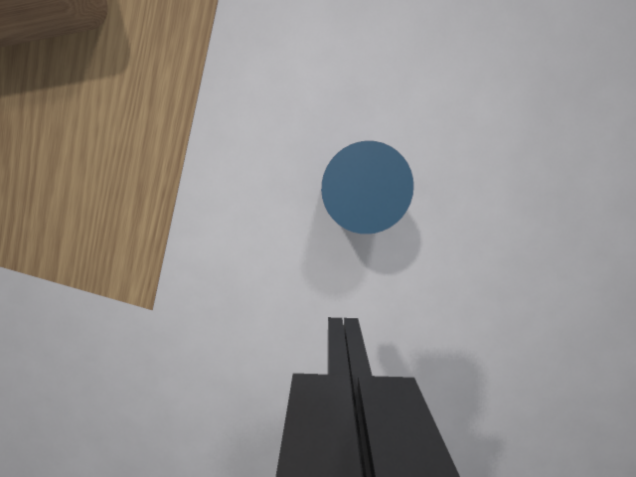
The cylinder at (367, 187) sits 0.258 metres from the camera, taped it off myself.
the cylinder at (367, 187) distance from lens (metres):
0.258
